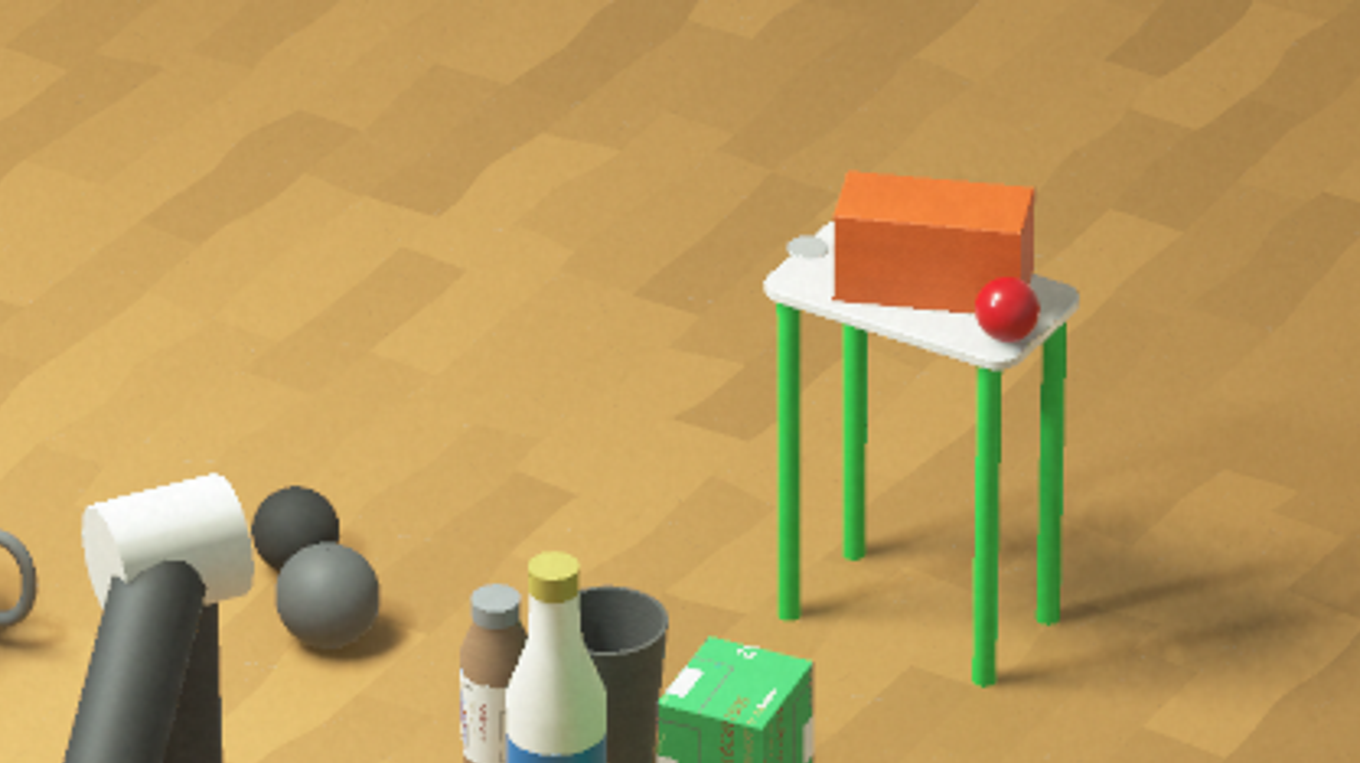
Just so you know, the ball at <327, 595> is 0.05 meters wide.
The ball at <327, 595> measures 0.05 meters across.
